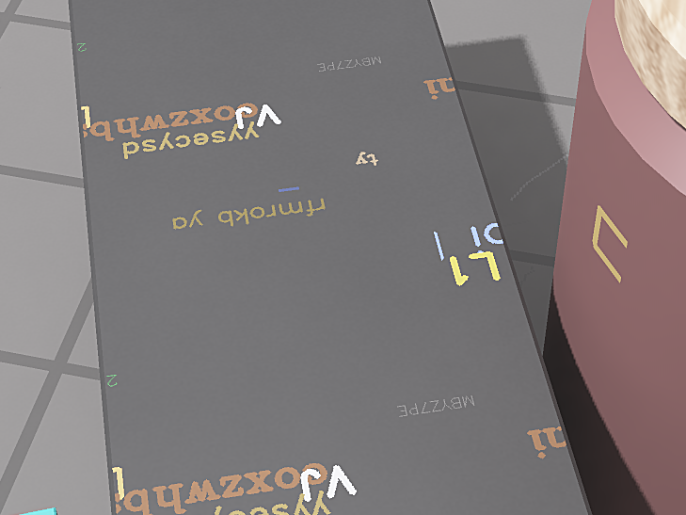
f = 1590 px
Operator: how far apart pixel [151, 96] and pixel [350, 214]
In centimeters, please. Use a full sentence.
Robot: The 3D distance between pixel [151, 96] and pixel [350, 214] comes to 4.7 cm.
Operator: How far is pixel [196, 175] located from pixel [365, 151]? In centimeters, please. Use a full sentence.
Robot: Pixel [196, 175] and pixel [365, 151] are 3 cm apart.
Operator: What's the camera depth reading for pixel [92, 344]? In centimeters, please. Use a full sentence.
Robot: Along the camera's viewing axis, pixel [92, 344] is 34.4 cm out.
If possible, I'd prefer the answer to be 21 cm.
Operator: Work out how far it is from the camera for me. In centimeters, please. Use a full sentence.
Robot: Pixel [92, 344] sits 34.4 cm from the camera.
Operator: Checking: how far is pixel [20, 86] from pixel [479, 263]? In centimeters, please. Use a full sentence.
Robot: The 3D distance between pixel [20, 86] and pixel [479, 263] comes to 17.4 cm.
